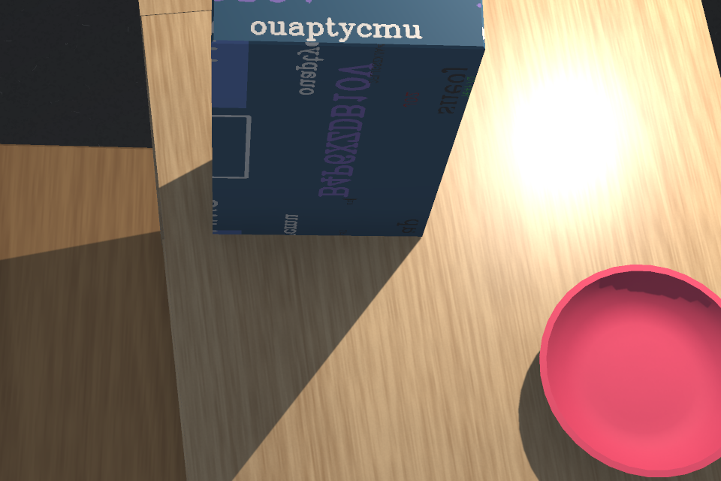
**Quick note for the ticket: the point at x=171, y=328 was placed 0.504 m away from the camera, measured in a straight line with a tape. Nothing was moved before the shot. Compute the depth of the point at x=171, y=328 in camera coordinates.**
0.504 m

